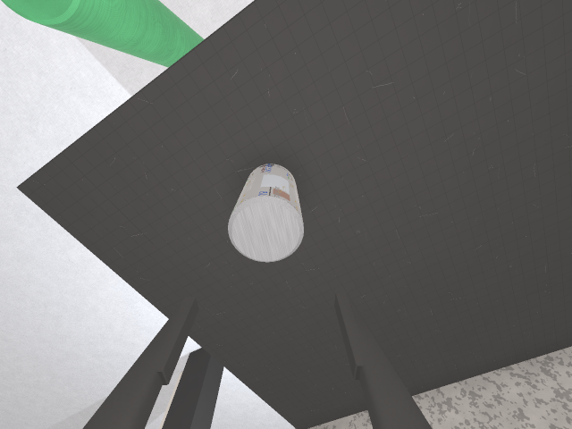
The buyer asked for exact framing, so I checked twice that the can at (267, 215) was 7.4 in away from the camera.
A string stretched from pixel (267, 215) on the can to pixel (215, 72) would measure 6.9 in.
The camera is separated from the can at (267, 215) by 7.4 in.
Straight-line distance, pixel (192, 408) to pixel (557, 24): 67.4 in.
